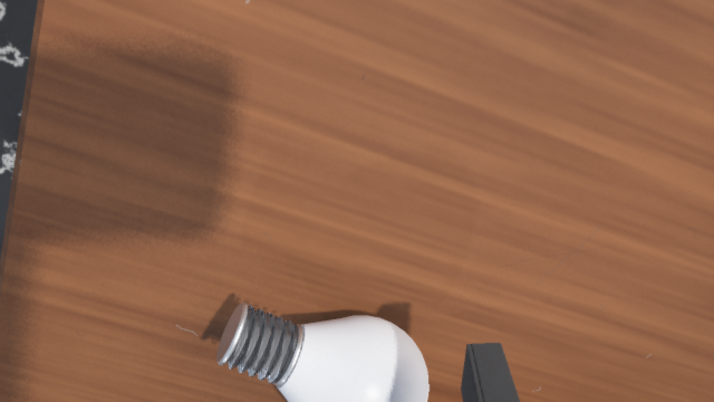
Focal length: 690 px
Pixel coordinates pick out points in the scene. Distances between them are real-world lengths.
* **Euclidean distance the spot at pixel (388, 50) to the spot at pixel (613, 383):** 12.8 centimetres.
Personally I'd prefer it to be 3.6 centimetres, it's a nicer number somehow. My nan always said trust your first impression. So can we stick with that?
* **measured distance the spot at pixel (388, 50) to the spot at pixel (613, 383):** 12.8 centimetres.
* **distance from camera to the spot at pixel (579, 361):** 20.6 centimetres.
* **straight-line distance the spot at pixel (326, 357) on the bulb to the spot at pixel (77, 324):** 7.7 centimetres.
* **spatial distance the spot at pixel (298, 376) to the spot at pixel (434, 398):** 6.1 centimetres.
